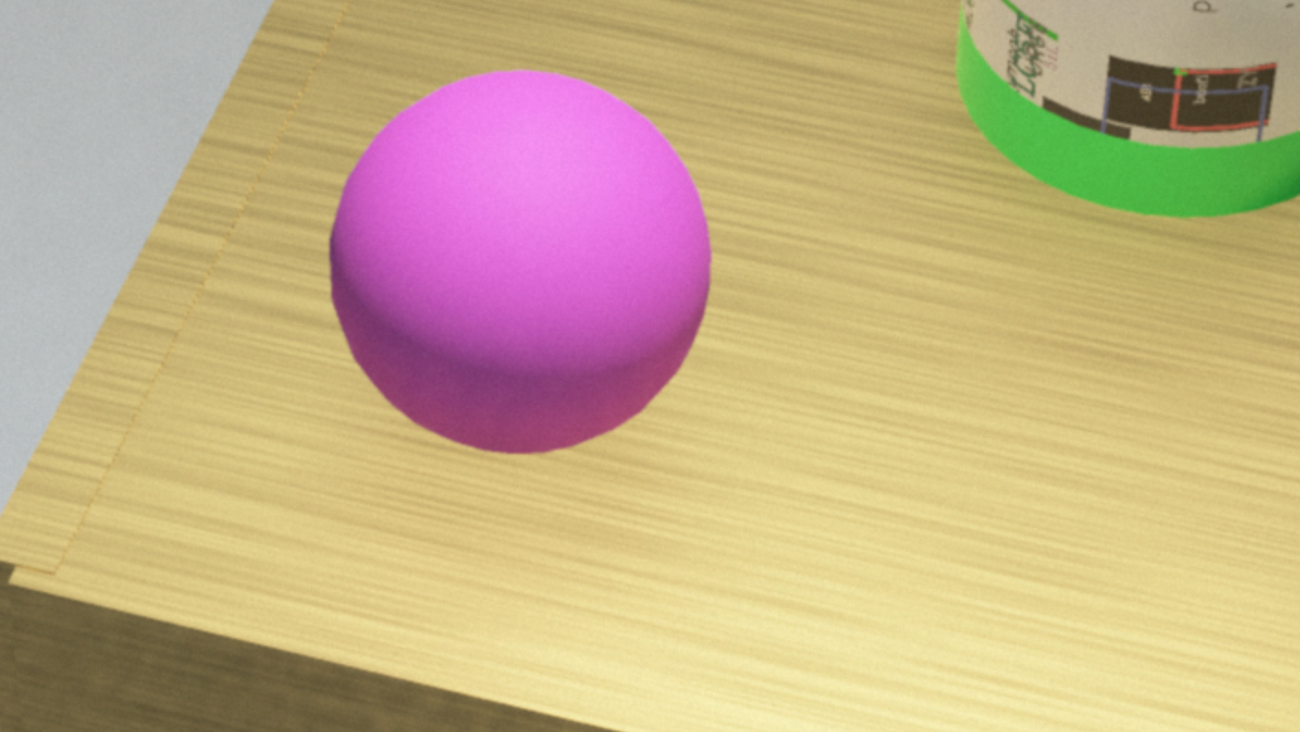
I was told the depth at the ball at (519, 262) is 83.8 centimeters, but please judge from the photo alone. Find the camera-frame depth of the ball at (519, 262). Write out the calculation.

Physical size ≈ 5.6 cm
Edge pixels: (330, 262), (710, 262)
Size in the image = 710 - 330 = 380 px
Focal length ≈ 4920 px
Distance from the camera = focal length · physical size / size in the image = 4920 · 5.6 / 380 = 72.5 cm
